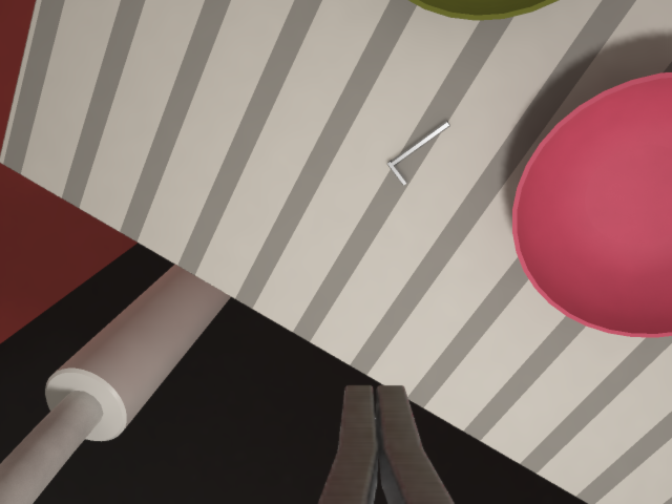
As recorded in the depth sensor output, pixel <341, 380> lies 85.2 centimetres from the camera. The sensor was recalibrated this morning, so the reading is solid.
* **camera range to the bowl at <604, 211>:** 34.6 centimetres
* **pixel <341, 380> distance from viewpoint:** 85.2 centimetres
